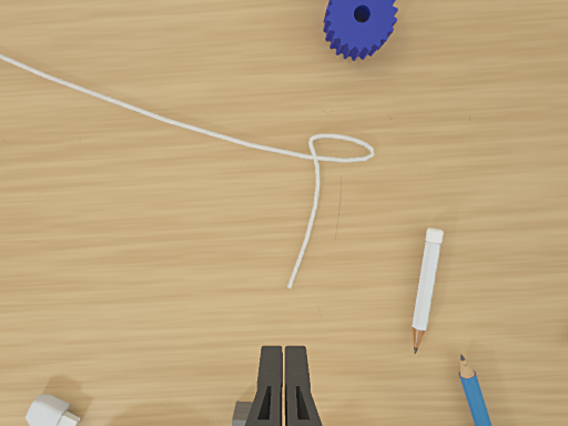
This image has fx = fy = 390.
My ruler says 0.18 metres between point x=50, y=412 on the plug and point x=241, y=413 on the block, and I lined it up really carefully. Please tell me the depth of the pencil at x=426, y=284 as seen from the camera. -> 0.34 metres
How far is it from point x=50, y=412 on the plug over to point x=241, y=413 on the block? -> 0.18 metres
